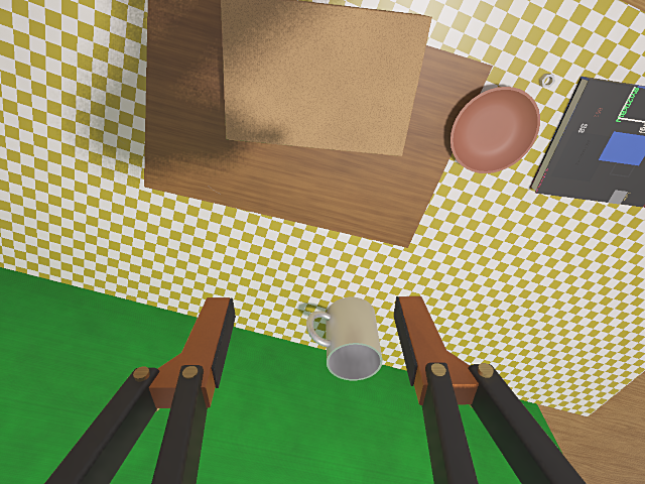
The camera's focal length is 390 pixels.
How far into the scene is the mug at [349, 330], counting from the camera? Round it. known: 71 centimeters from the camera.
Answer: 71 centimeters.
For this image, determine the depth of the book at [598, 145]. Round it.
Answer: 59 centimeters.
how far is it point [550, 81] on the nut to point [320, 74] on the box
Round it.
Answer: 34 centimeters.
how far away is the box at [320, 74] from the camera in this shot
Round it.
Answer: 50 centimeters.
